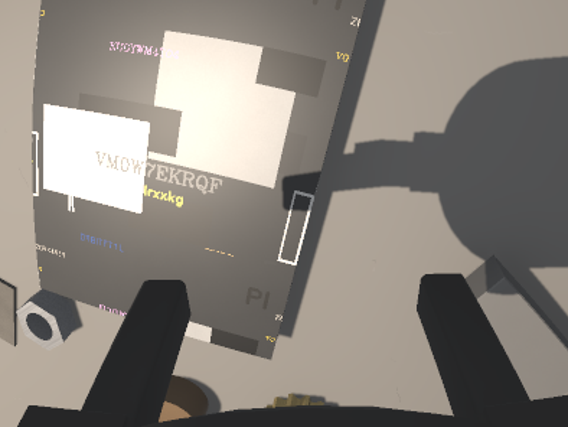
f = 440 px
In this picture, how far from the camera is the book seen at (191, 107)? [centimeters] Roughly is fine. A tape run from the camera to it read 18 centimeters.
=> The camera is 18 centimeters from the book seen at (191, 107).
